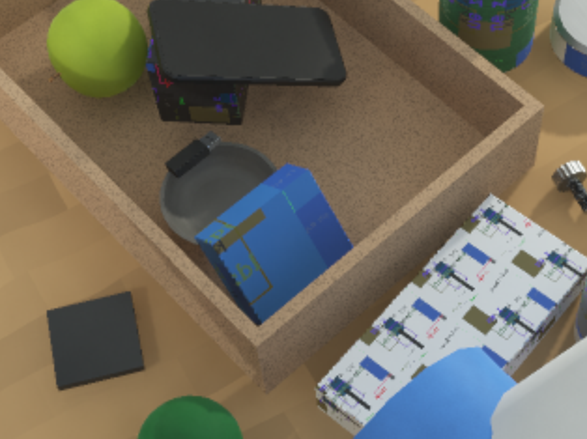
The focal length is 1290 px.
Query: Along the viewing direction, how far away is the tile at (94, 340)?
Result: 882 mm
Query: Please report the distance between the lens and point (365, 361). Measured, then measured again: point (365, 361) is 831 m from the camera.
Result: Roughly 831 mm. The 831 m figure must have the wrong number or unit.
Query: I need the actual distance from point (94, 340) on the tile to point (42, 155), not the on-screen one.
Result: 153 mm
